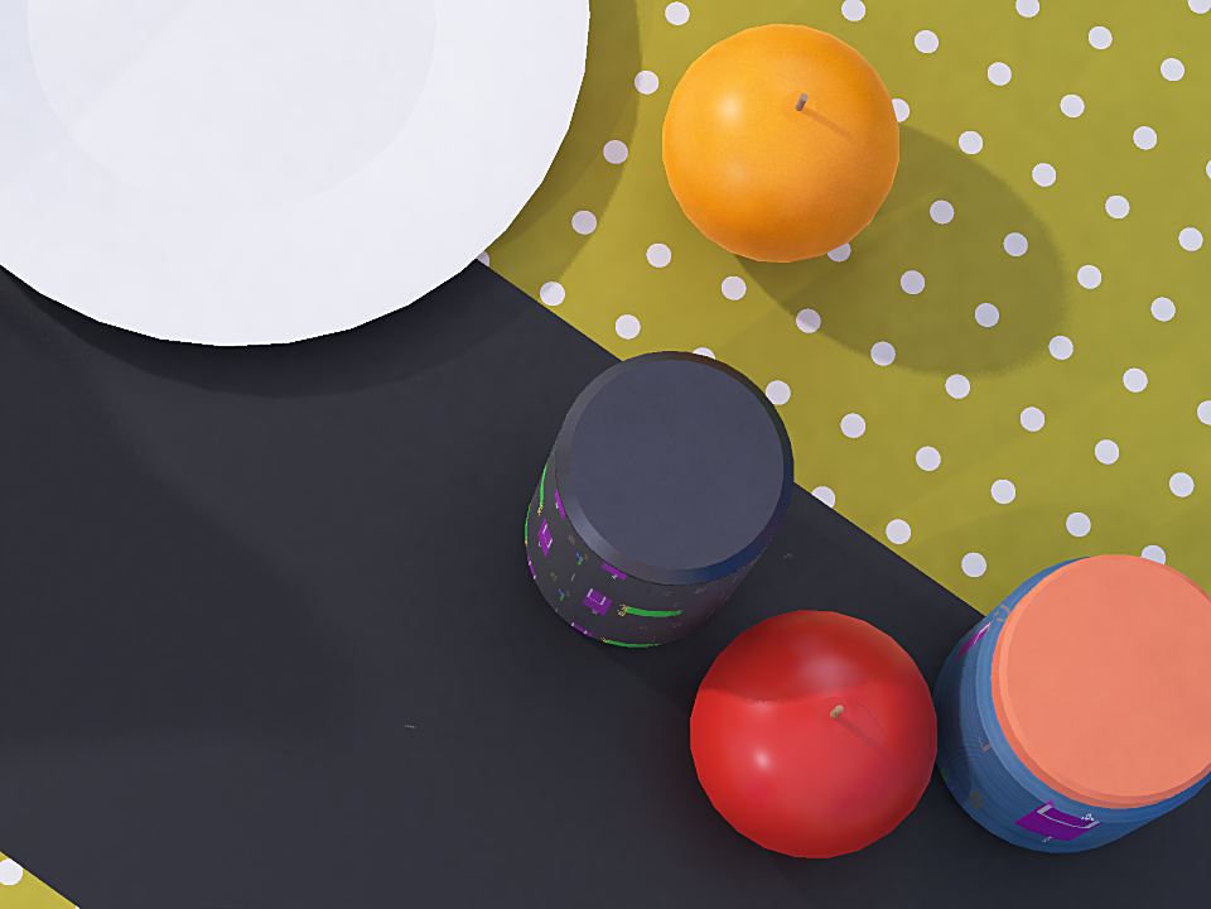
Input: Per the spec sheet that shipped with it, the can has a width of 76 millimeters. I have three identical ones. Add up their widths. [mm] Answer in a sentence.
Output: Going by the figure you gave, it's 228 millimeters.
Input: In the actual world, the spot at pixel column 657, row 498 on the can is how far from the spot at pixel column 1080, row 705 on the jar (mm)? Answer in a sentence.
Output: As the crow flies, the spot at pixel column 657, row 498 on the can to the spot at pixel column 1080, row 705 on the jar is 154 millimeters.
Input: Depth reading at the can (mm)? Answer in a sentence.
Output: The can has a depth from the camera of 1157 millimeters.
